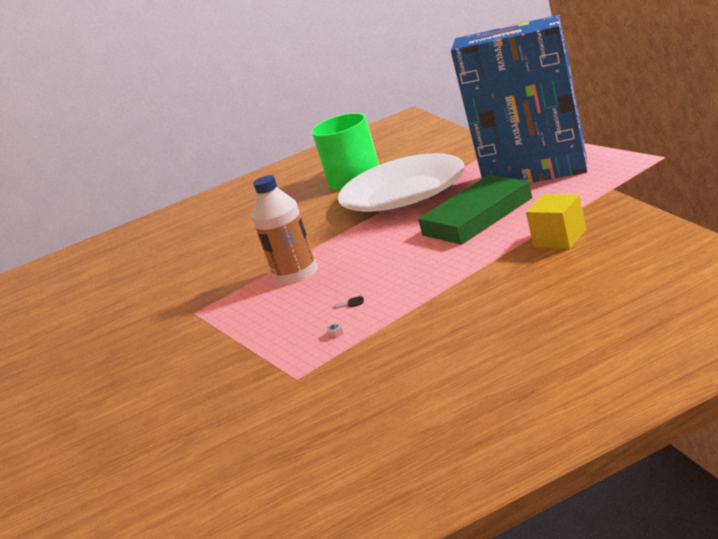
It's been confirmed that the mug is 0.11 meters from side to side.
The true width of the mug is 0.11 meters.
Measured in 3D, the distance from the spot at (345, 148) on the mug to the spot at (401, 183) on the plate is 0.14 meters.
